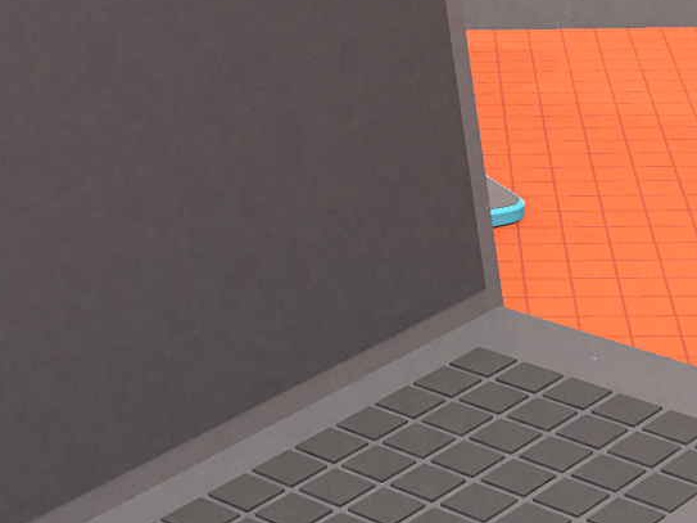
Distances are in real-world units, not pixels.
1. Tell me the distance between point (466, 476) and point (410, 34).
156 mm.
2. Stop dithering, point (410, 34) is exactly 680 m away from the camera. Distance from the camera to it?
I think there's been a mix-up: it looks like 675 mm, not 680 m.
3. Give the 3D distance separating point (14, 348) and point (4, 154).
54 mm.
